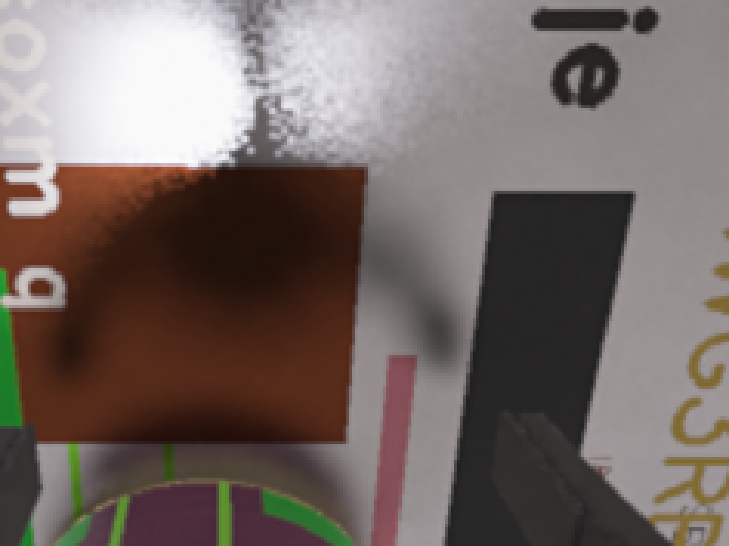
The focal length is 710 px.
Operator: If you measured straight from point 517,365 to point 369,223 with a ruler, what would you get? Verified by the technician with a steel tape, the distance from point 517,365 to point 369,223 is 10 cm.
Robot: 10 cm
